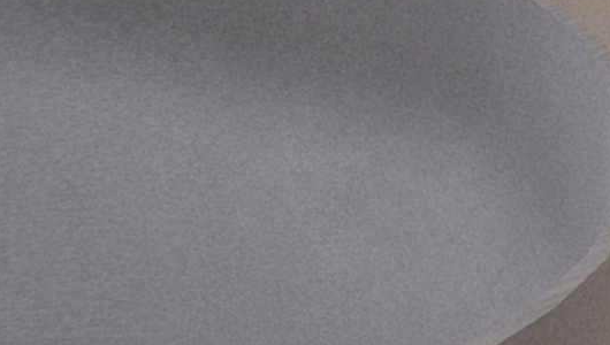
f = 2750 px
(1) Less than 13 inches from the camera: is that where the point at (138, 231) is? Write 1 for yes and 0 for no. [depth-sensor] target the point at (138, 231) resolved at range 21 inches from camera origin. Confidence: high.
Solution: 0
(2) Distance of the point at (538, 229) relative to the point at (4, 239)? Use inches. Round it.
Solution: I get 4 inches.
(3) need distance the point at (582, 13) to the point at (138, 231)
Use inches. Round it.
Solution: 66 inches
